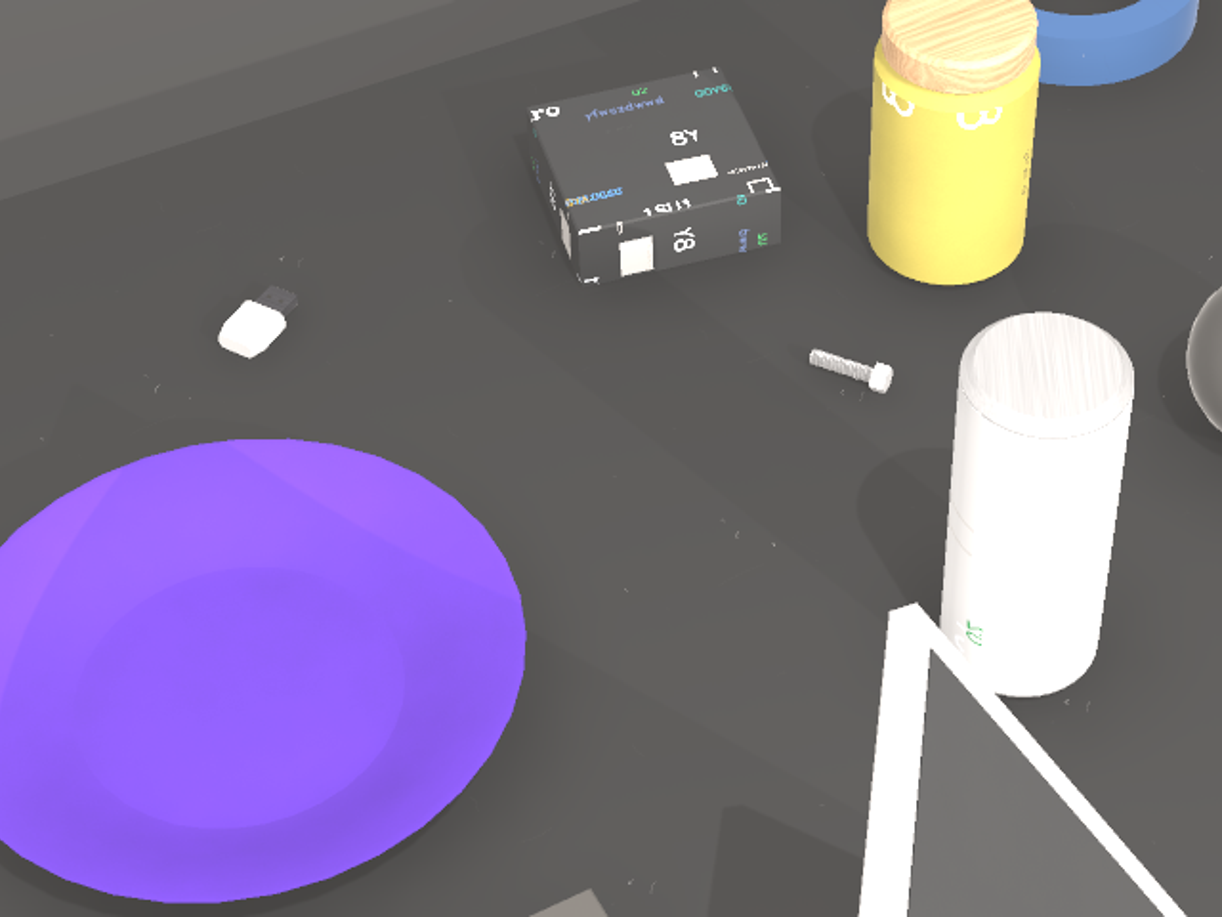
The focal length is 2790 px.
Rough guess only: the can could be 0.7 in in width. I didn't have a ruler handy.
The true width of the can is 2 in.
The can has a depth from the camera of 33.5 in.
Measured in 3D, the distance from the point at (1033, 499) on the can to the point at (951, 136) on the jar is 7.7 in.
